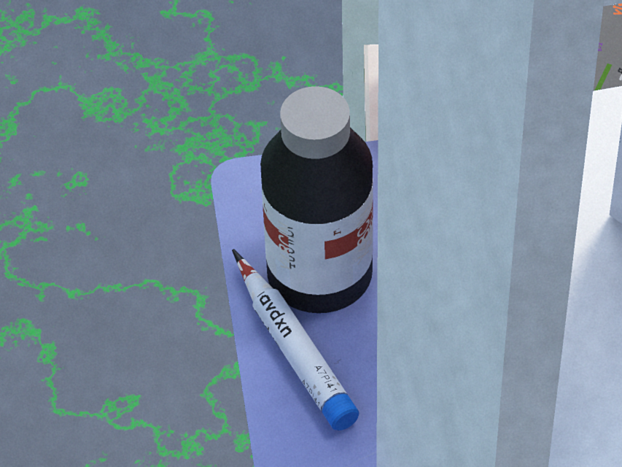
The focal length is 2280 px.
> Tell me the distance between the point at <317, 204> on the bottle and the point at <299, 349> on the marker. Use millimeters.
Roughly 75 mm.
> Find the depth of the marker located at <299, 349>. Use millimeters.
Roughly 1029 mm.
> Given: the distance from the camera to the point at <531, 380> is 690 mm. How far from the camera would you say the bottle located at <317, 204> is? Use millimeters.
Roughly 1064 mm.
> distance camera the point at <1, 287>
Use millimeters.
Roughly 2058 mm.
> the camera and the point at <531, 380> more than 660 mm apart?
Yes.
